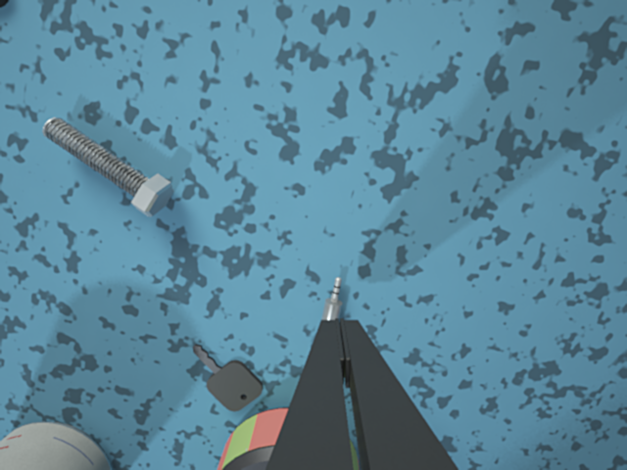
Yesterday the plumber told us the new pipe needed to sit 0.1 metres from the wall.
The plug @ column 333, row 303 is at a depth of 0.175 metres.
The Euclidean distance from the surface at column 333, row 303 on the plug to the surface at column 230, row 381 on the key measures 0.08 metres.
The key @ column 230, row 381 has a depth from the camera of 0.192 metres.
